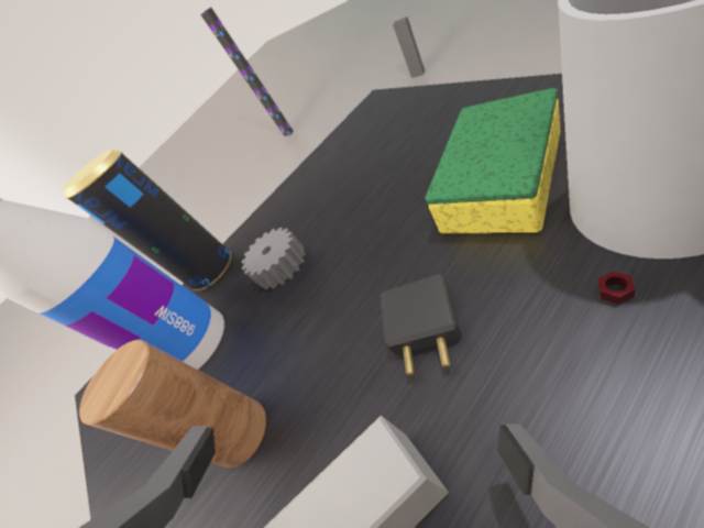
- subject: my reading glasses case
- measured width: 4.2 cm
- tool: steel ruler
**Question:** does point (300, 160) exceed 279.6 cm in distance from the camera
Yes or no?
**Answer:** No

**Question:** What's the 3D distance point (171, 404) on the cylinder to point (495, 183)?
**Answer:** 20.3 cm

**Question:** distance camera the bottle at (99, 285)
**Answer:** 21.3 cm

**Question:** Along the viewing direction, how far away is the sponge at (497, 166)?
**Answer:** 20.6 cm

